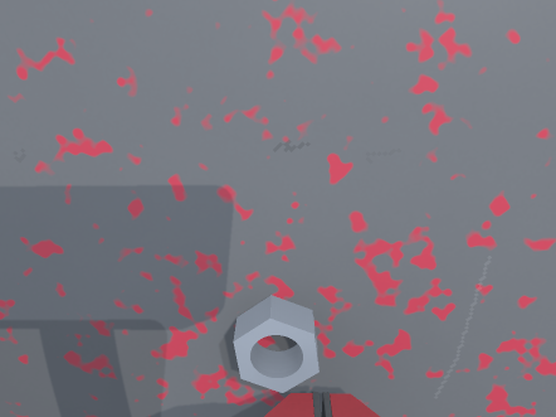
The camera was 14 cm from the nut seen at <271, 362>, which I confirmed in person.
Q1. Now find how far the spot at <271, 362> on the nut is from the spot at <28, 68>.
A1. I get 9 cm.

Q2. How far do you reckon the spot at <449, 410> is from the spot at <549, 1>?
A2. I get 10.5 cm.

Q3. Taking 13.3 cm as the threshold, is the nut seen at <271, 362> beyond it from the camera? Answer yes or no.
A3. yes

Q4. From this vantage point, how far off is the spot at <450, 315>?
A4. 13.9 cm.

